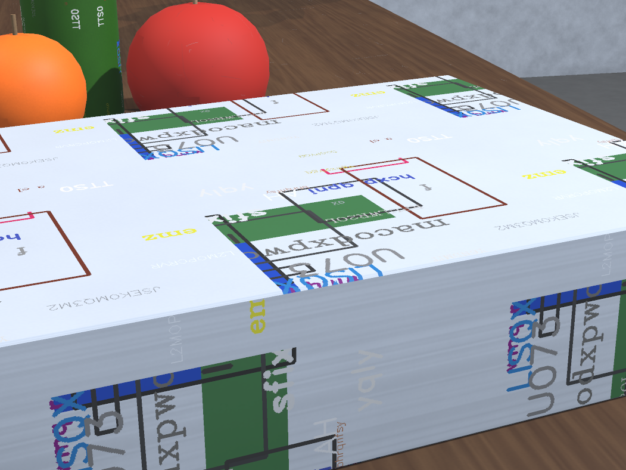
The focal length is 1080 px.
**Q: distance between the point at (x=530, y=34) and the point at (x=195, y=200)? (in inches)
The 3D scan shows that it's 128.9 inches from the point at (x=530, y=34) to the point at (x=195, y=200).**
I get 128.9 inches.

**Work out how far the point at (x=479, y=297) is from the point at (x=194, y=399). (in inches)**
2.6 inches

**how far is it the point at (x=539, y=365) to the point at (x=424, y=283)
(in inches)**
I get 1.6 inches.

